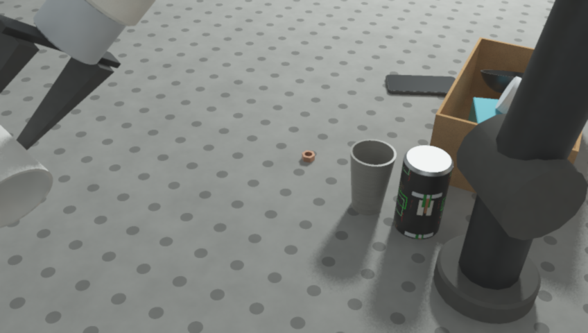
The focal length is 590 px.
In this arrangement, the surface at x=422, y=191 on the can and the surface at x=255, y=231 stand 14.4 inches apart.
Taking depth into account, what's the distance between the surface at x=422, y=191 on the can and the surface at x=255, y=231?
14.4 inches
